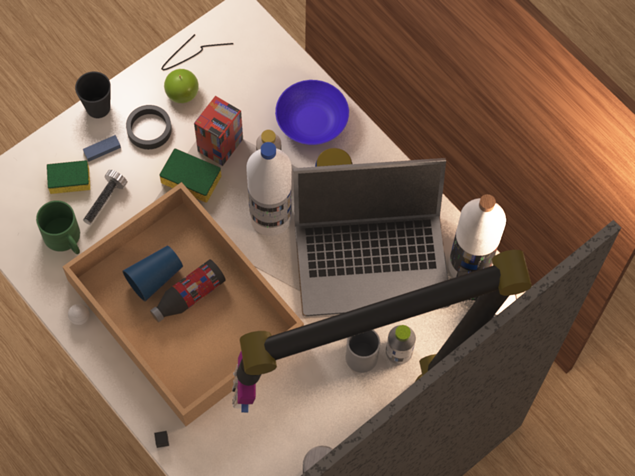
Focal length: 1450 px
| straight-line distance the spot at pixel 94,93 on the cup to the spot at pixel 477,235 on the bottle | 3 ft |
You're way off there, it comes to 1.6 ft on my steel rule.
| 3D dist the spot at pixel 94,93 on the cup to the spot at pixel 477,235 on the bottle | 1.6 ft |
